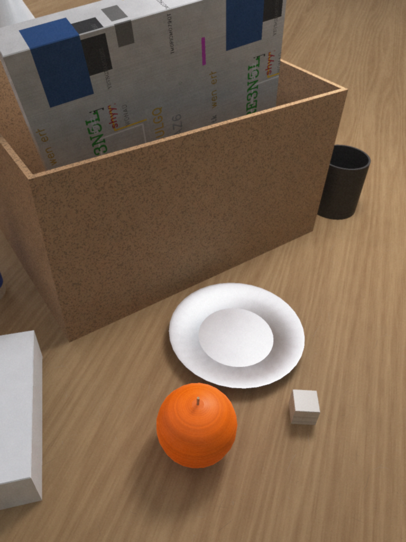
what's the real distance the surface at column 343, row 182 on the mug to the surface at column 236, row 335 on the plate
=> about 12.1 in
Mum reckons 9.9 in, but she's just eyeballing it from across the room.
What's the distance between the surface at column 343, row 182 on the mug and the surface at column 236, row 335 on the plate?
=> about 12.1 in
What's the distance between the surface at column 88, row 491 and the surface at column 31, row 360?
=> about 5.4 in
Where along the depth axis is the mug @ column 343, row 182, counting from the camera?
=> about 27.5 in
